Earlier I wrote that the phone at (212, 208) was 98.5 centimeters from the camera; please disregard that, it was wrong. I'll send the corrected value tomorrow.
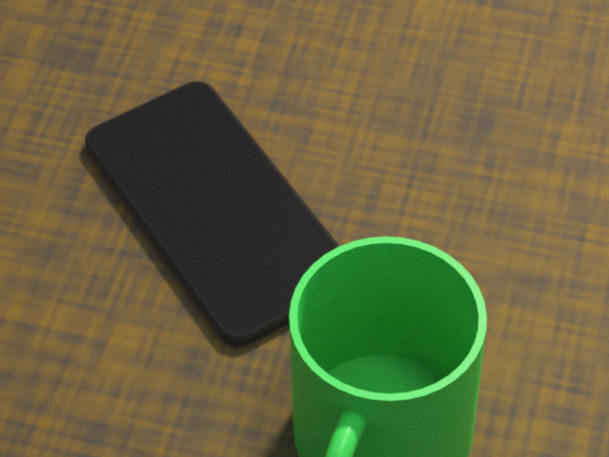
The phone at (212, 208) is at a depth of 81.7 centimeters.
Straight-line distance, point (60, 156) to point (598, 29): 27.6 centimeters.
